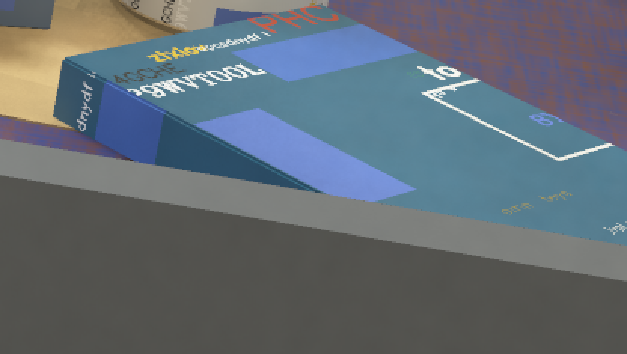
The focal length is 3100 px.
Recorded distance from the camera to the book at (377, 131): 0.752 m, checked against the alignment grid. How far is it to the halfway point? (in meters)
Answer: 0.376 m
